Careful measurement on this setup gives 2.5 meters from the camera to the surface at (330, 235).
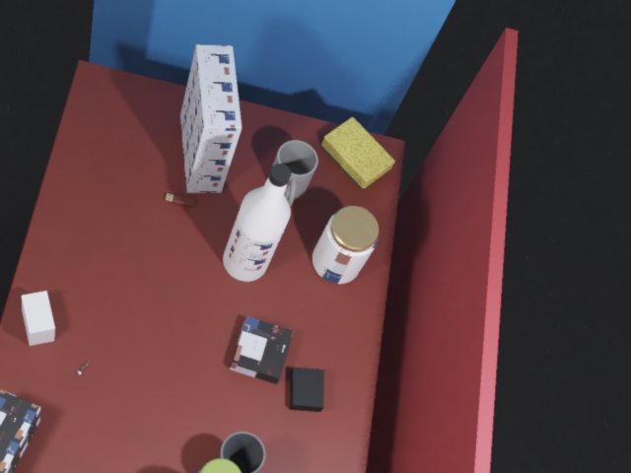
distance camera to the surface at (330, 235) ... 2.5 meters
